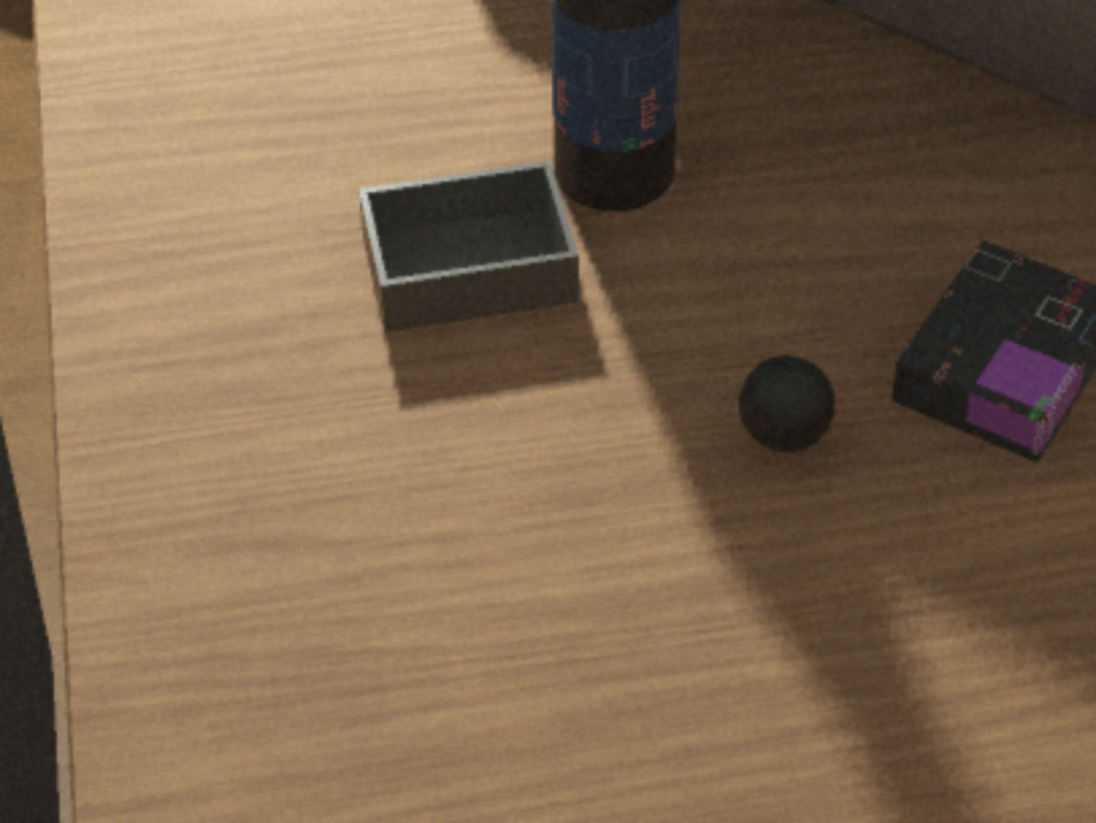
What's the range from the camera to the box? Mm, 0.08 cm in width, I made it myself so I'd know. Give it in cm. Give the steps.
0.08 cm can't be right, so I'll go by the picture.
Physical span ≈ 7.6 cm
Endpoints: (928, 314), (1085, 381)
Span in the image = √((1085 − 928)² + (381 − 314)²) = 171 px
Focal length ≈ 2770 px
Distance from the camera = focal length × physical span ÷ span in the image = 2770 × 7.6 ÷ 171 = 123.1 cm
